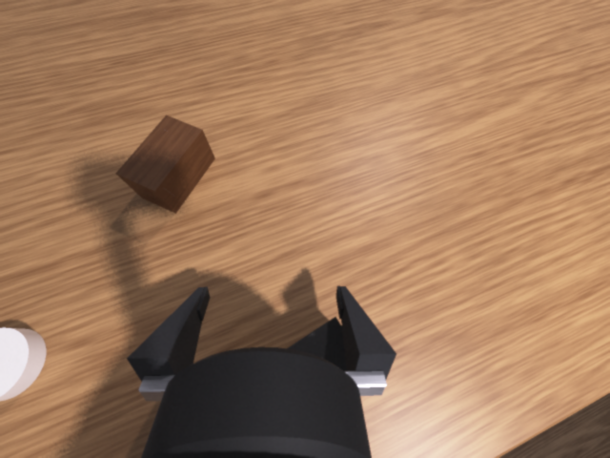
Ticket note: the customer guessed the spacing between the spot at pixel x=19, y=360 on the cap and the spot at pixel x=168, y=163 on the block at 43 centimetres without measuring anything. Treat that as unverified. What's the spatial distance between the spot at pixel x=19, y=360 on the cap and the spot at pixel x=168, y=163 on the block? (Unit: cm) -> ~13.7 cm
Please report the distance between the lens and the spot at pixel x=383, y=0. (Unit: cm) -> ~30.9 cm
